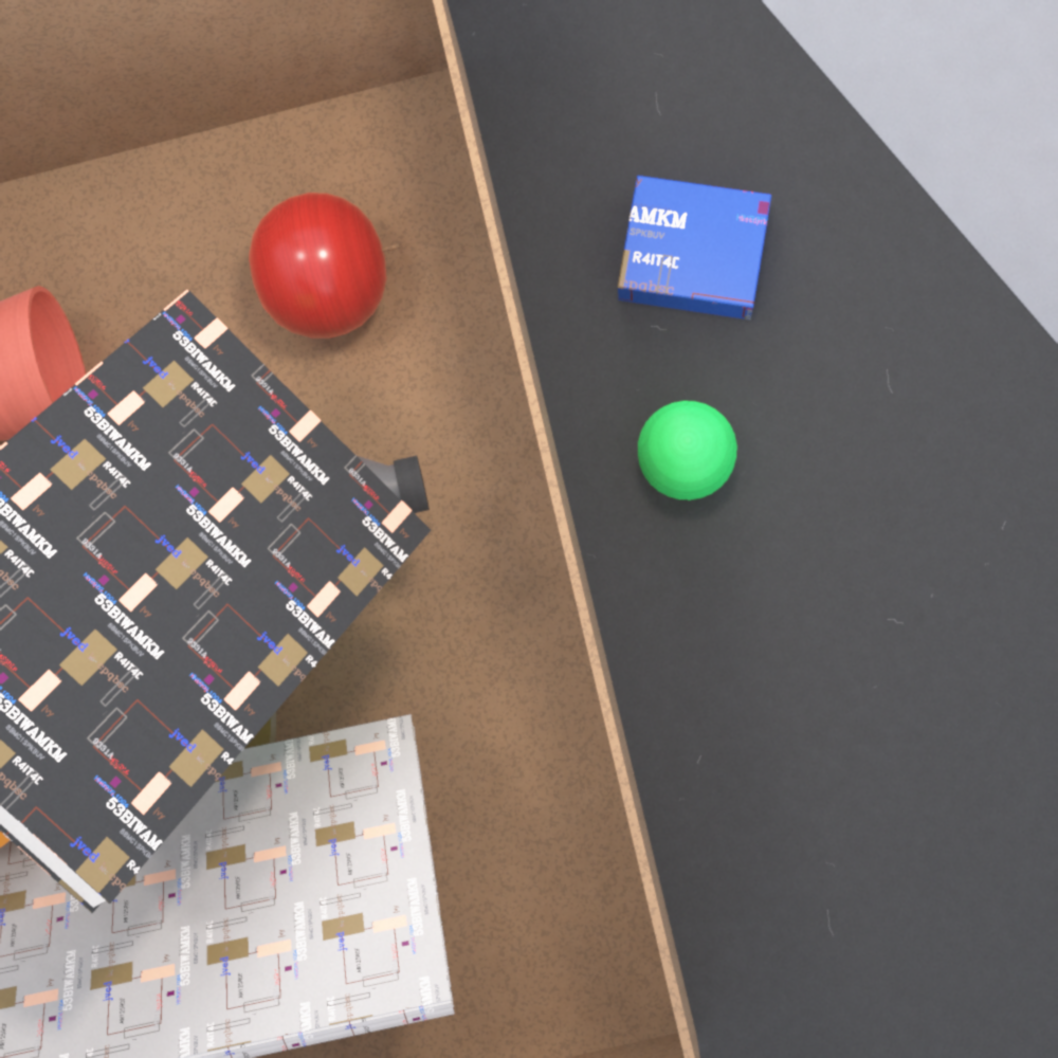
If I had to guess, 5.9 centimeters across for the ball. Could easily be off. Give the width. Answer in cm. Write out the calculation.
Distance from the camera ≈ 88.8 cm
Edge pixels: (638, 450), (735, 450)
Span in pixels = 735 − 638 = 97 px
Focal length ≈ 1570 px
Physical span = distance from the camera × span in pixels ÷ focal length = 88.8 × 97 ÷ 1570 = 5.5 cm
